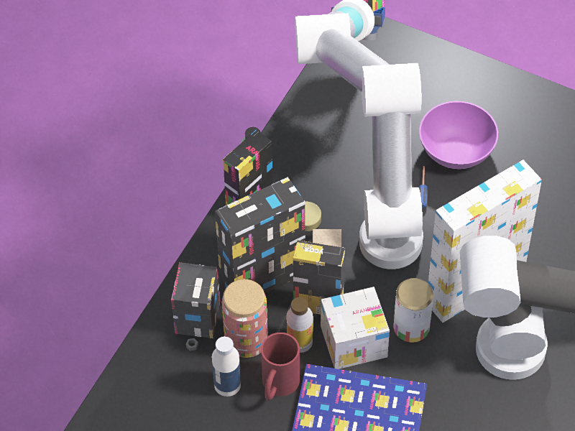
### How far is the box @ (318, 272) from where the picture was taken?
3.14 m

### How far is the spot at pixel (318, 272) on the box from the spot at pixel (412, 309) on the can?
0.18 m

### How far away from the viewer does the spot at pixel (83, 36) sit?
4.49 m

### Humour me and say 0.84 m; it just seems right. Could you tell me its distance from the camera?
4.49 m

